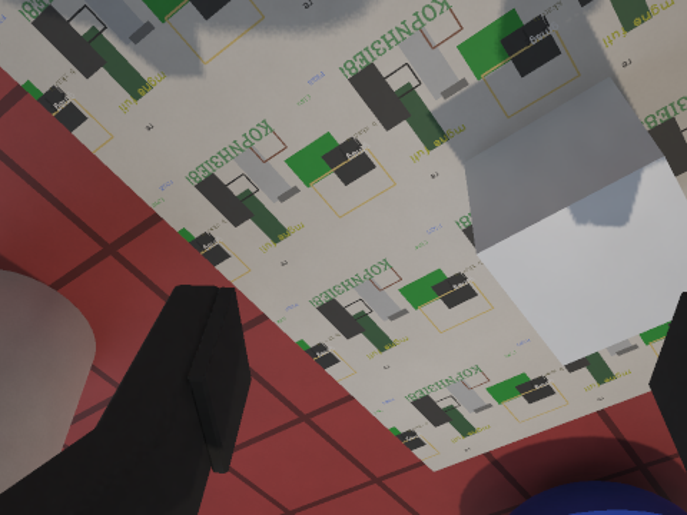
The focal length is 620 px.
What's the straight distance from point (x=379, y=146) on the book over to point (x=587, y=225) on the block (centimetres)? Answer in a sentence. A straight line from point (x=379, y=146) on the book to point (x=587, y=225) on the block would be 6.1 centimetres long.
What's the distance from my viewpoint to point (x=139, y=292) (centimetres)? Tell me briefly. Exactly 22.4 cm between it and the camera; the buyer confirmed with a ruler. The z-distance from the camera to point (x=139, y=292) is 22.4 centimetres.
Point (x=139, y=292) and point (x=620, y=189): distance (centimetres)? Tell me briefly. Going straight from point (x=139, y=292) to point (x=620, y=189) covers 16.6 centimetres.
